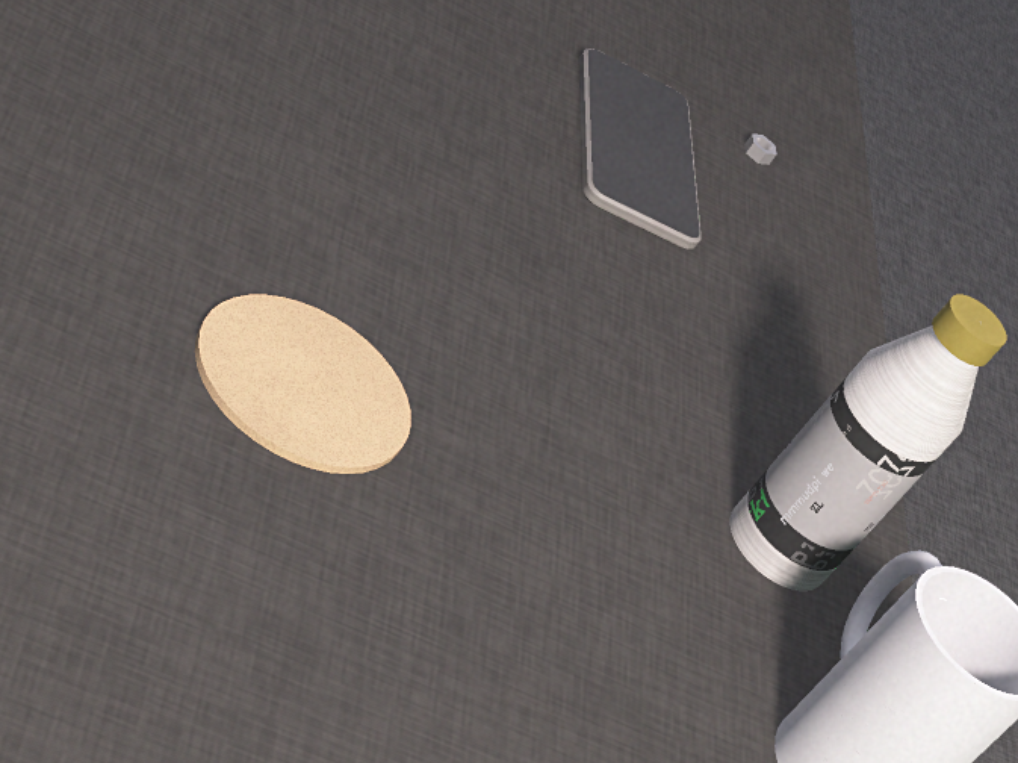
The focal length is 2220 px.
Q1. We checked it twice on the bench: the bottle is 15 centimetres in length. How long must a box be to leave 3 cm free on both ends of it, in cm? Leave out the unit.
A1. 21

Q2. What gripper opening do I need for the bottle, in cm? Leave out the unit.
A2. 4.9

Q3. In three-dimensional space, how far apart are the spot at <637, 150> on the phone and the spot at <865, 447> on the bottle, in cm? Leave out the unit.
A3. 28.3

